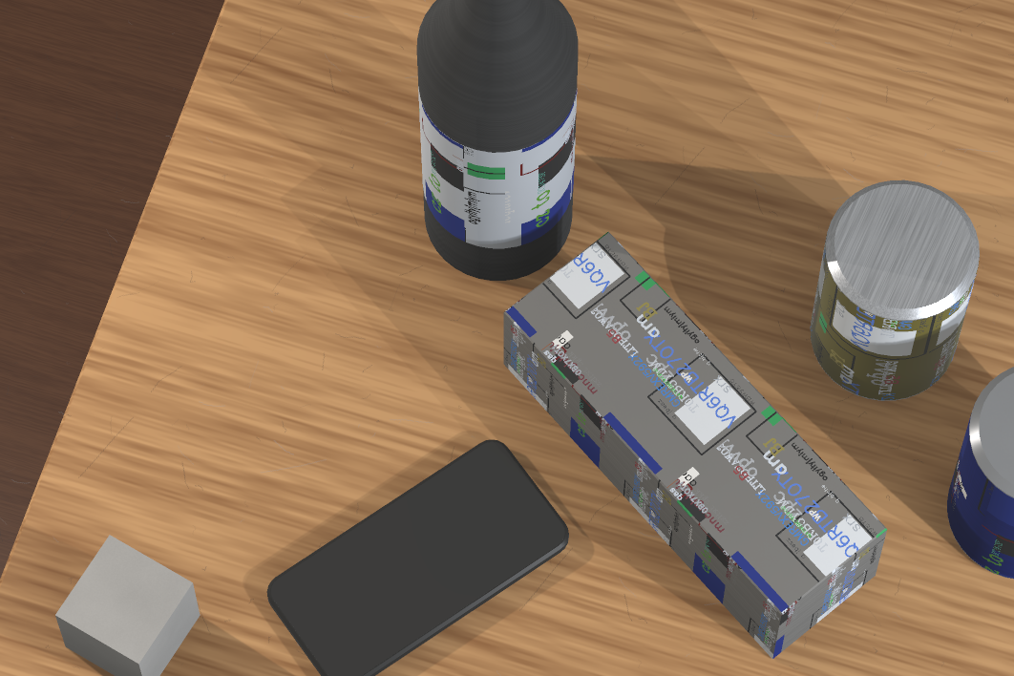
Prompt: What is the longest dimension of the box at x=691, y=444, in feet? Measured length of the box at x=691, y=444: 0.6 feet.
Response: 0.6 feet.

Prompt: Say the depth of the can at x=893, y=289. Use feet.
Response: 5.3 feet.

